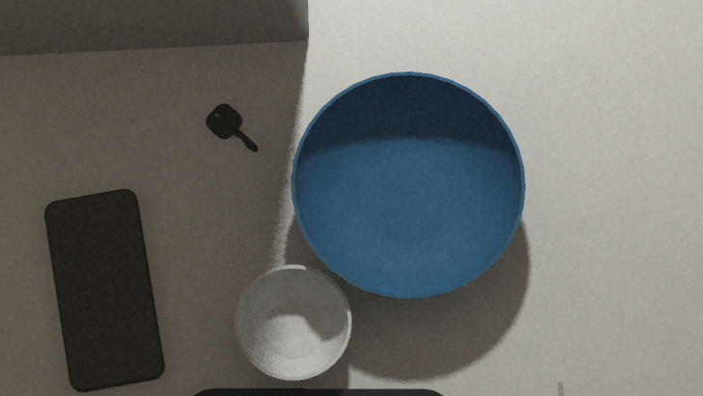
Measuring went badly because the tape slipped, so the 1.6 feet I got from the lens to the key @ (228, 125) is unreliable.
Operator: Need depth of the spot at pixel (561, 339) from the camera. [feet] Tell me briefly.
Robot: The camera is 5.8 feet from the spot at pixel (561, 339).
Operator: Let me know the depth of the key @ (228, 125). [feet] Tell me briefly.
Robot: Looks like 5.9 feet.
